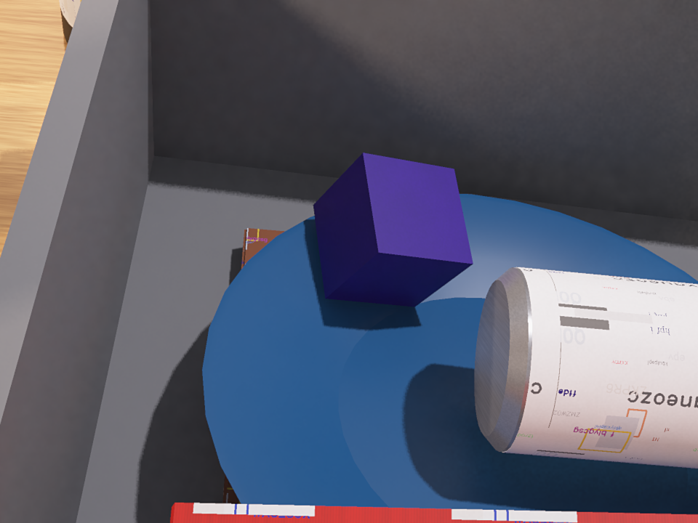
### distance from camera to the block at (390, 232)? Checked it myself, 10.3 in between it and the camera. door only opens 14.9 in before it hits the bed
According to the information above, 10.3 in.

